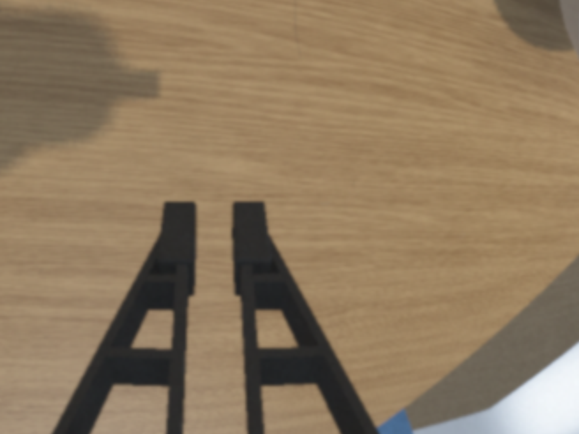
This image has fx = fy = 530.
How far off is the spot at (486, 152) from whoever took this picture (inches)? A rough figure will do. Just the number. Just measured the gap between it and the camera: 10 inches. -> 10
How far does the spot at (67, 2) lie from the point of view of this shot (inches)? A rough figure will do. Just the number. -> 5
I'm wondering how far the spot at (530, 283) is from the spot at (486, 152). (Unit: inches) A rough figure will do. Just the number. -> 8
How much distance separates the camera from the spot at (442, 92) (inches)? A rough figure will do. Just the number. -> 8
